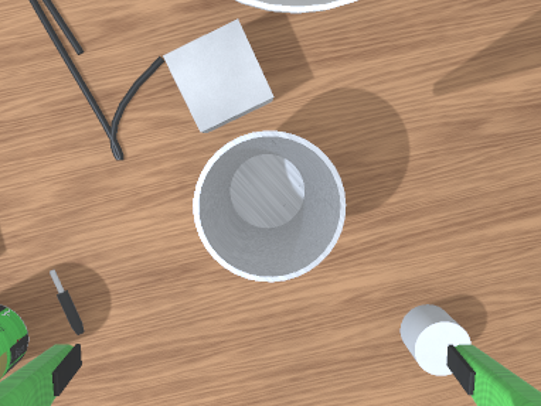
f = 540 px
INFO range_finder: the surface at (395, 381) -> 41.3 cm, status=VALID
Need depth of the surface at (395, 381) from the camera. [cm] 41.3 cm.
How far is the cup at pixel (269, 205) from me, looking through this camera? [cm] Approximately 39 cm.
